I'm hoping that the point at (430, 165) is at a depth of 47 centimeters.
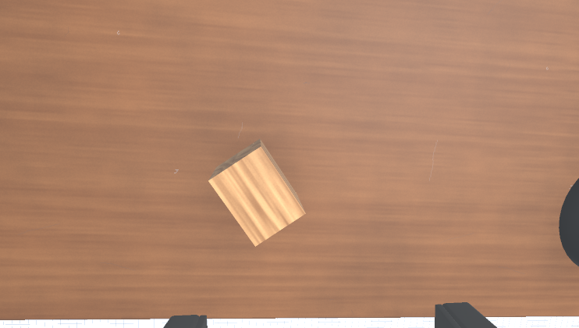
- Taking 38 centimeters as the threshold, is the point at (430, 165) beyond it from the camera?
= No
